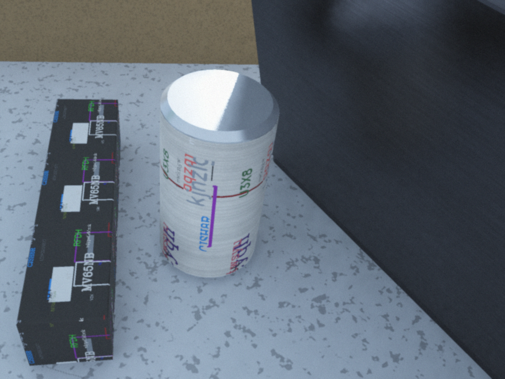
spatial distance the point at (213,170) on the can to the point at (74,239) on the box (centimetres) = 9.5
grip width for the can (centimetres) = 6.3
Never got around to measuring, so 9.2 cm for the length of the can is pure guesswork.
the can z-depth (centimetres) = 29.1
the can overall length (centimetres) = 13.2
